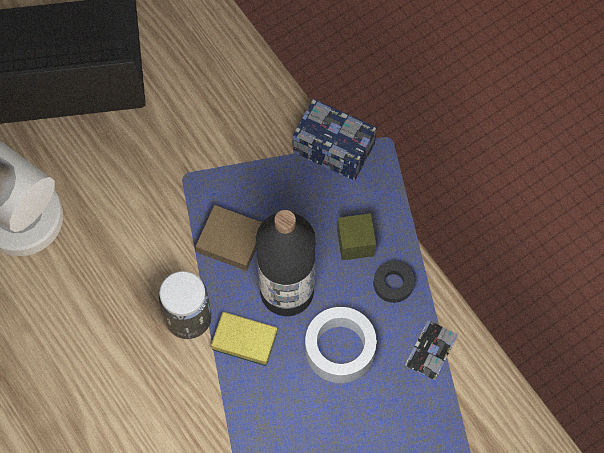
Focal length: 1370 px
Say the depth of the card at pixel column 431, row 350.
2.2 m
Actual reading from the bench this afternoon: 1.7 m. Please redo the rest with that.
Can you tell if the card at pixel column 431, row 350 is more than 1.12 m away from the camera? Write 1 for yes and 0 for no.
1
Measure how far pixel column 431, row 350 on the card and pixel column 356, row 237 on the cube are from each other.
0.17 m
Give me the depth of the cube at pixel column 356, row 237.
1.71 m
